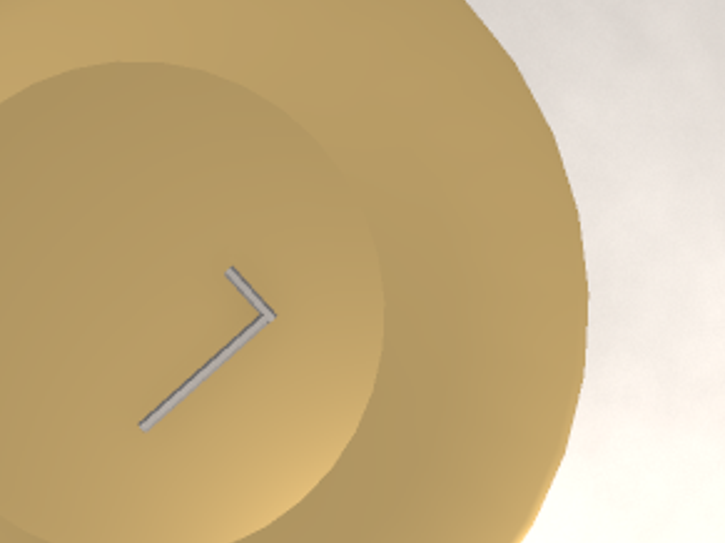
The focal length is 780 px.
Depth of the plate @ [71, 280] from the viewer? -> 195 millimetres
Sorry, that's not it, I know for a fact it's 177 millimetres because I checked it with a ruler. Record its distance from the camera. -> 177 millimetres
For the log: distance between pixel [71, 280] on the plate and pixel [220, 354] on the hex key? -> 41 millimetres
